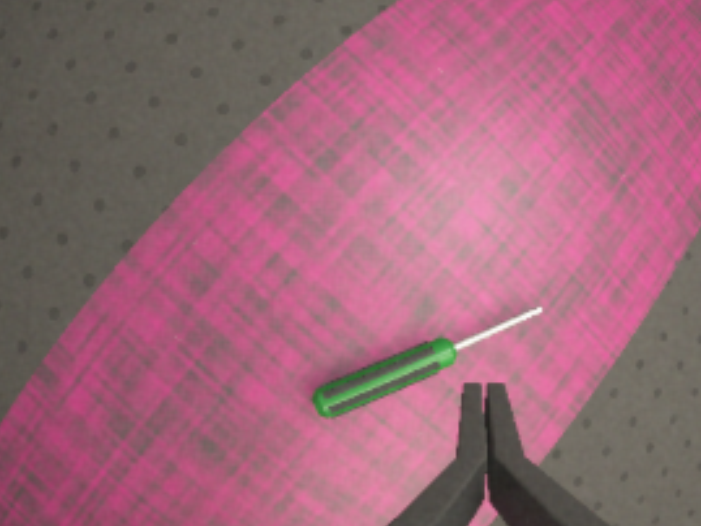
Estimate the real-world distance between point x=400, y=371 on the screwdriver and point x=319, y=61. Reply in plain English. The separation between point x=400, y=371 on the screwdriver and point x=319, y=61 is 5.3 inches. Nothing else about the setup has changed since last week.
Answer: Based on your figure, 5.3 inches.
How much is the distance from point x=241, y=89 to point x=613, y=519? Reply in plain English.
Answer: It comes to 10.9 inches.
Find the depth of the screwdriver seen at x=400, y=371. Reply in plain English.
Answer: 7.6 inches from the camera.
